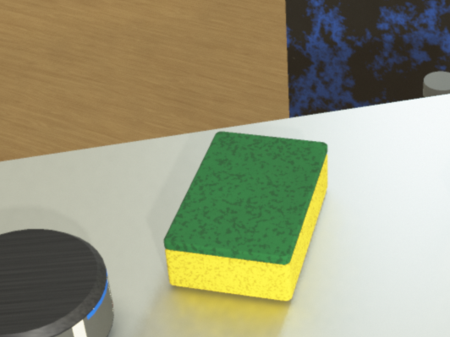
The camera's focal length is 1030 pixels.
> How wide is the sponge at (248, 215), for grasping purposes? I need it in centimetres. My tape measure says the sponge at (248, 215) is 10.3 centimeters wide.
10.3 centimeters wide.
